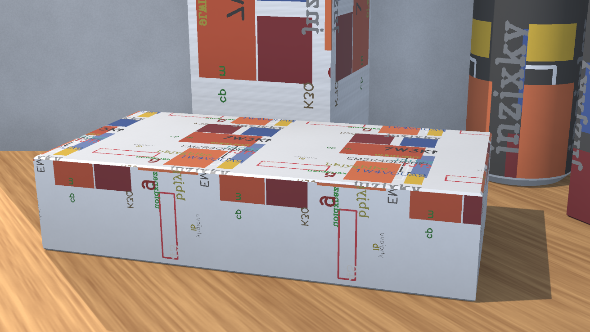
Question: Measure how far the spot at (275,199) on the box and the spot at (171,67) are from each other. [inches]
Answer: ~7.1 inches.

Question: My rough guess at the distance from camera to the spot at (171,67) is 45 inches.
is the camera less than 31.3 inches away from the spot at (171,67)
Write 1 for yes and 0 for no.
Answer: 1

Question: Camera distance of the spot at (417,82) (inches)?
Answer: ~16 inches.

